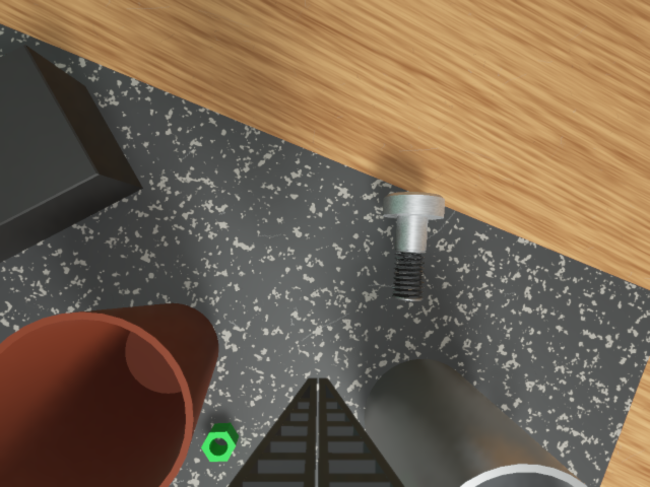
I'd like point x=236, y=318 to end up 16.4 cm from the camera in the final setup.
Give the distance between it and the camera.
~20.6 cm
